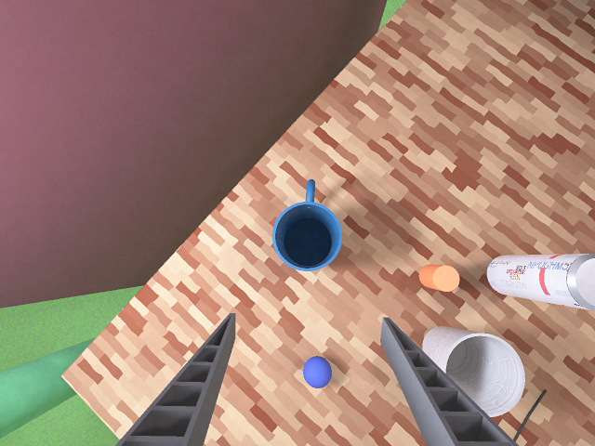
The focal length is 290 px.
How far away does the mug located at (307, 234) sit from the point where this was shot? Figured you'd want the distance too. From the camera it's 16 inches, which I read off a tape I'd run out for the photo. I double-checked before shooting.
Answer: 16 inches
